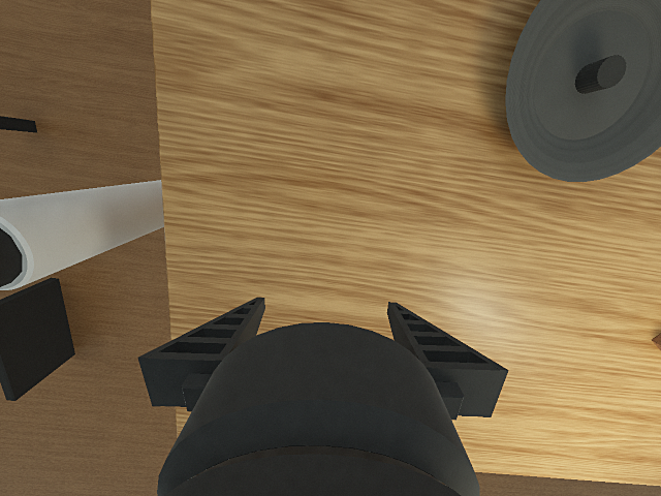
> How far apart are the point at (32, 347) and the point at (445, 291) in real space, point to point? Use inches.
59.7 in
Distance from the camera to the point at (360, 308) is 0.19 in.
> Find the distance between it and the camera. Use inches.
That 0.19 in doesn't fit this picture. I'd estimate 11.9 in.
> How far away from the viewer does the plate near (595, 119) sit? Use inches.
9.3 in
